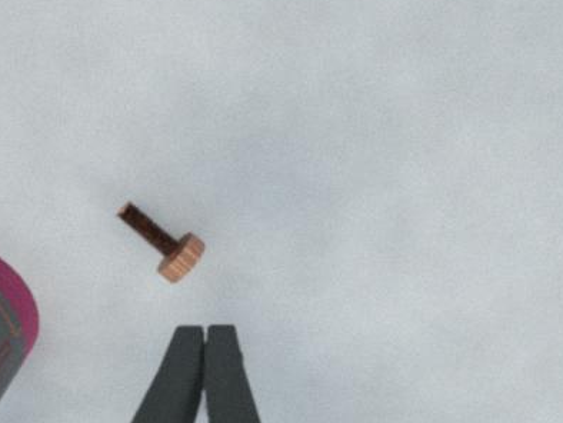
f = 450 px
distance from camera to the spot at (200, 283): 6.9 inches
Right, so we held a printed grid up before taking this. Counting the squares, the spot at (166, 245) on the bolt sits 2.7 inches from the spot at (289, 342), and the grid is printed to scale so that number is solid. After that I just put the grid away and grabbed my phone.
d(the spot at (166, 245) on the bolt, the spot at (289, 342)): 2.7 inches
